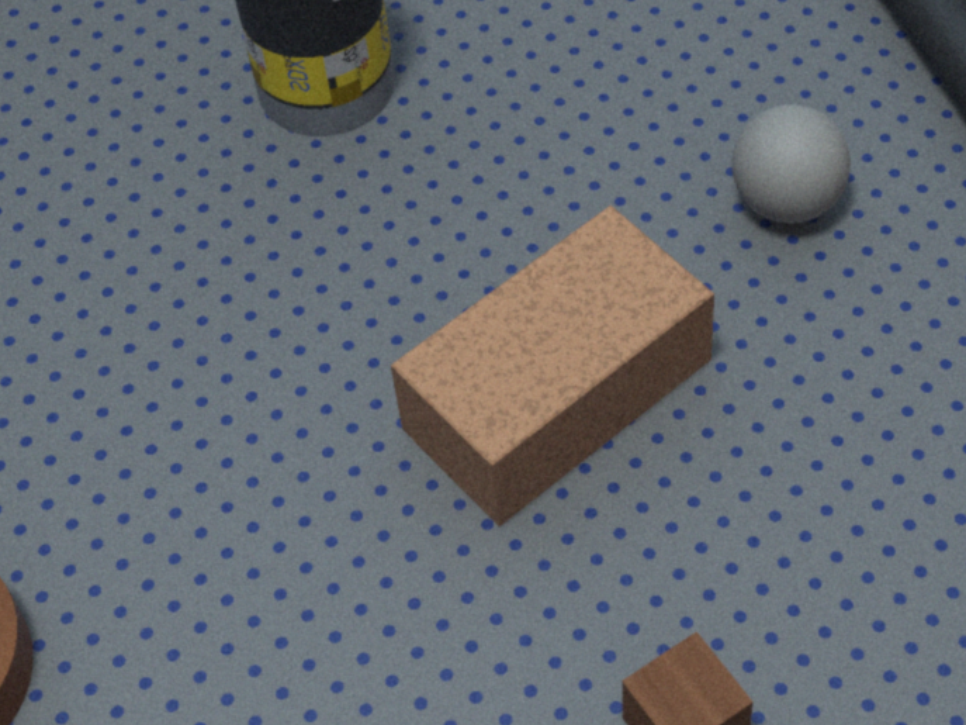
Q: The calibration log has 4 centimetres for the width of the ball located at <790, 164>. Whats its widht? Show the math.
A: Physical span = 4.0 cm (as stated)
There's nothing to calculate: the width is 4.0 cm.
